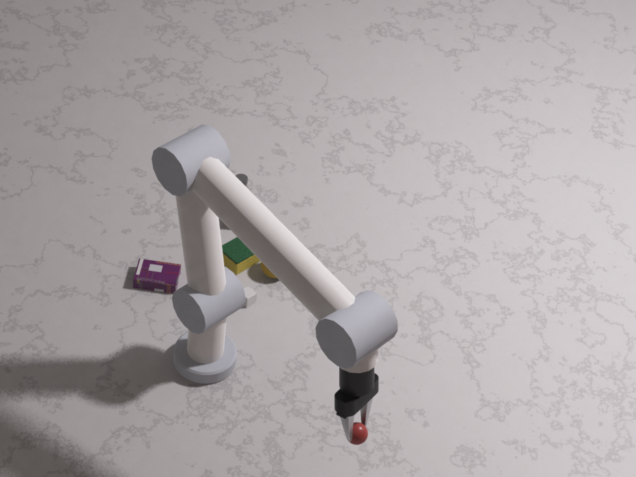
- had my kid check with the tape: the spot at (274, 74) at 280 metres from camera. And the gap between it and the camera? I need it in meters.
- Roughly 3.6 metres. The 280 metres figure must have the wrong number or unit.
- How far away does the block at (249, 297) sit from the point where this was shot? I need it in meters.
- 2.95 metres
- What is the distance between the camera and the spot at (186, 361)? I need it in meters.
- 2.78 metres
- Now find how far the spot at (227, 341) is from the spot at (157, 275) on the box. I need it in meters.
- 0.25 metres
